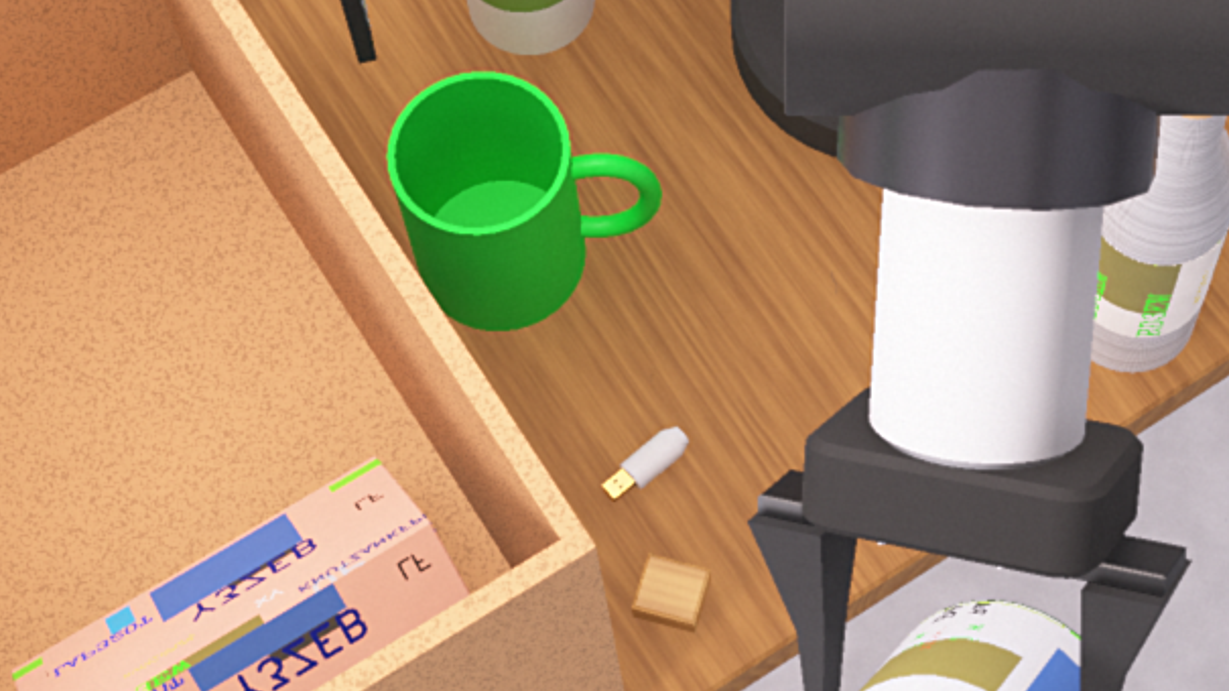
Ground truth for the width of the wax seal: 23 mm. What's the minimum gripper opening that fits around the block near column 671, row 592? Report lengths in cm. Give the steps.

Distance from the camera ≈ 113.4 cm
Endpoints: (640, 584), (703, 601)
Apparent size = √((703 − 640)² + (601 − 584)²) = 65 px
Focal length ≈ 2680 px
Physical size = distance from the camera × apparent size ÷ focal length = 113.4 × 65 ÷ 2680 = 2.8 cm
